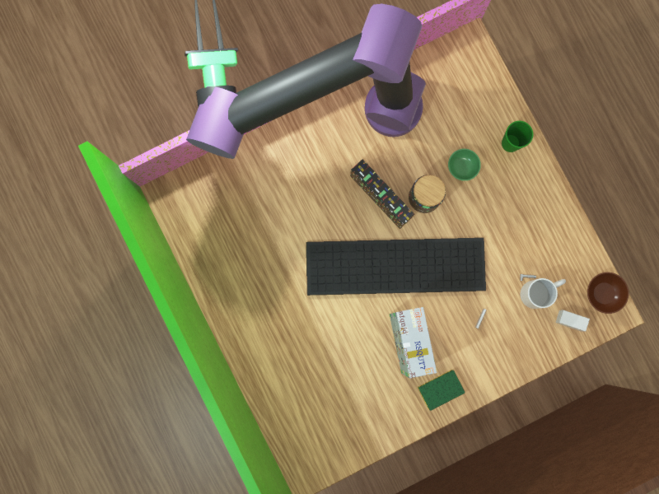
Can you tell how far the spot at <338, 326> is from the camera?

7.2 ft

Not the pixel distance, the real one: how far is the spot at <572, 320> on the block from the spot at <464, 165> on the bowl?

1.5 ft

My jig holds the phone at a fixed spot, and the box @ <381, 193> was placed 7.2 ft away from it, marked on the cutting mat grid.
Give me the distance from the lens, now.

7.2 ft

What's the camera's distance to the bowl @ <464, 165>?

7.5 ft

